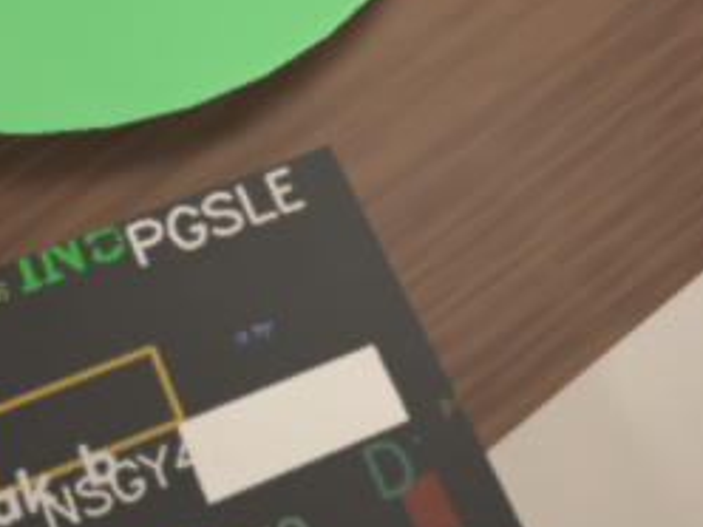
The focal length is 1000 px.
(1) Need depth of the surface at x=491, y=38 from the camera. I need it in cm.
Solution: roughly 29 cm
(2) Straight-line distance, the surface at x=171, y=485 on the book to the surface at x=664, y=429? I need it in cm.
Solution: roughly 12.4 cm
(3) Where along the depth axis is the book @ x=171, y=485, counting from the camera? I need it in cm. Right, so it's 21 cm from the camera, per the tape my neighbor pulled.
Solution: 21 cm
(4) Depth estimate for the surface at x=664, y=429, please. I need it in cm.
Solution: roughly 26.1 cm
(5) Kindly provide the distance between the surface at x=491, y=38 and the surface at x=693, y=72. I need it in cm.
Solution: roughly 5.8 cm
